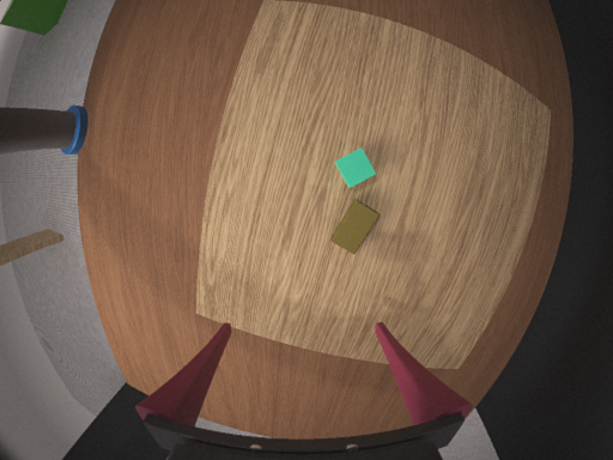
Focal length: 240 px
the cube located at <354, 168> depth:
212 mm
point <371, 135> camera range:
229 mm
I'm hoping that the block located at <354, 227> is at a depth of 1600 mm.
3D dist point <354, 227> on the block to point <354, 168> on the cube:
58 mm
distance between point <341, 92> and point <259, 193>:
142 mm
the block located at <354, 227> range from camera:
233 mm
